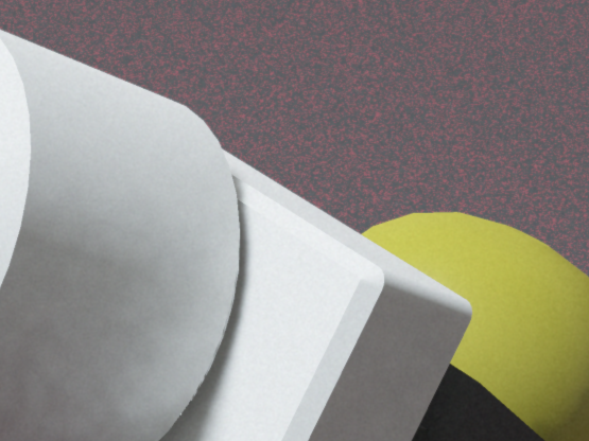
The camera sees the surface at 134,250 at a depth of 353 mm.
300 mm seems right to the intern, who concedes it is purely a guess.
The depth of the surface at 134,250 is 353 mm.
